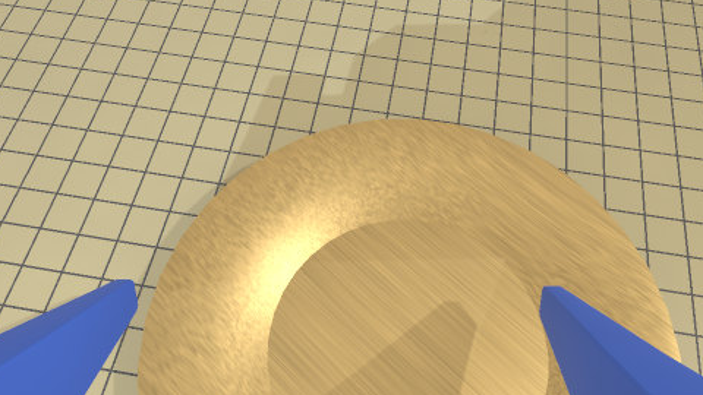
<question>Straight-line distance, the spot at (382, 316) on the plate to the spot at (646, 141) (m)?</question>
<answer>0.115</answer>
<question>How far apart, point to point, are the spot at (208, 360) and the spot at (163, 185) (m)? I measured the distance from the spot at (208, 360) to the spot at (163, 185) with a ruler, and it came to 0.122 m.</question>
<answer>0.122</answer>
